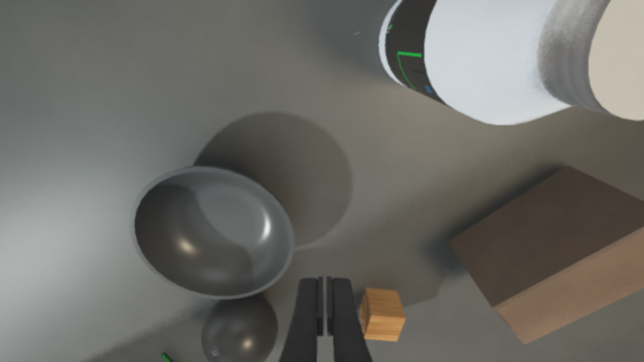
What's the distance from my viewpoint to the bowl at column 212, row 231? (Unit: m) 0.211 meters
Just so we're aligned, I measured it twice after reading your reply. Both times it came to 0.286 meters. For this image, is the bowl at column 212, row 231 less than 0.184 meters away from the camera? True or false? false
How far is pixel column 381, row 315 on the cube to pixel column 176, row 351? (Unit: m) 0.273 meters
